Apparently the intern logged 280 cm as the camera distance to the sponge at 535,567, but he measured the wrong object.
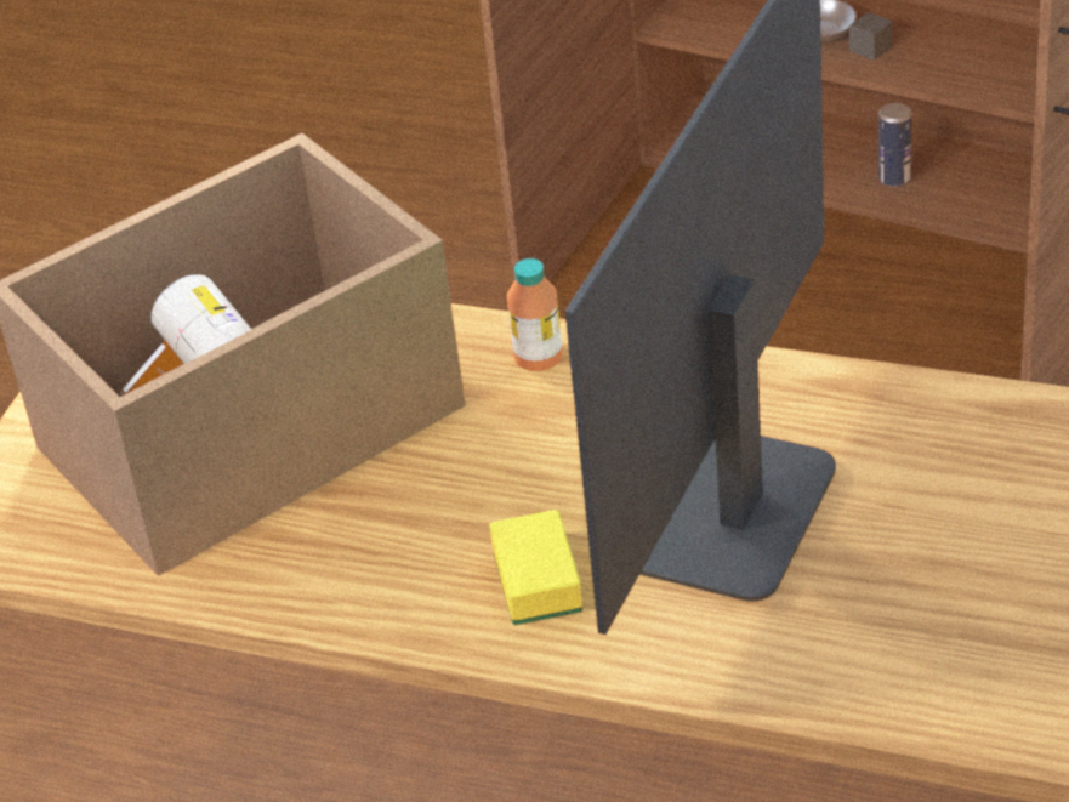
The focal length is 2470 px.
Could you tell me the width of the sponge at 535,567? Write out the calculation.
Distance from the camera ≈ 235.5 cm
Endpoints: (499, 574), (573, 560)
Size in the image = √((573 - 499)² + (574 - 560)²) = 75 px
True size = distance from the camera × size in the image / focal length = 235.5 × 75 / 2470 = 7.2 cm
